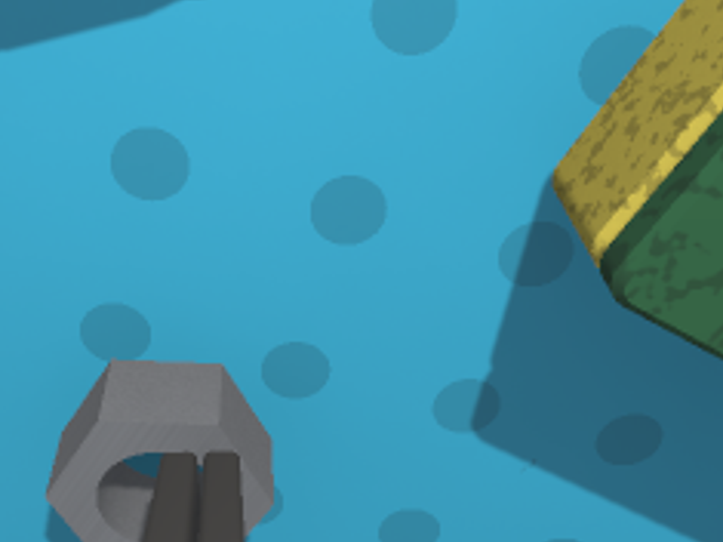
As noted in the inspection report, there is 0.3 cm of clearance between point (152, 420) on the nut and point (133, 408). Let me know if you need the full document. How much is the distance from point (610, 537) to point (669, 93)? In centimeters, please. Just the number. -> 6.6
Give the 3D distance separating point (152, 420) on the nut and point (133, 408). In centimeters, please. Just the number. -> 0.3
